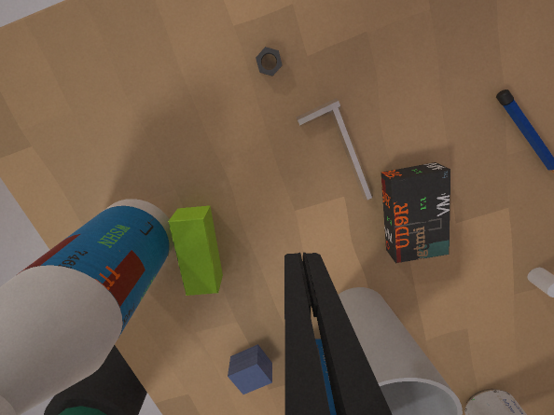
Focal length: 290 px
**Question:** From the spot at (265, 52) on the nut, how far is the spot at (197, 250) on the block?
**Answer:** That's roughly 15.1 cm.

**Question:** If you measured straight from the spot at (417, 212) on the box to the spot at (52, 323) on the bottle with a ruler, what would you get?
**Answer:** About 23 cm.

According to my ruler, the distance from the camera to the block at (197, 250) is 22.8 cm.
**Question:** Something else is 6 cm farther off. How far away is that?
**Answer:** It works out to 28.8 cm.

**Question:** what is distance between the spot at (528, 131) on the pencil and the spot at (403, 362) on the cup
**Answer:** Straight line: 18.7 cm.

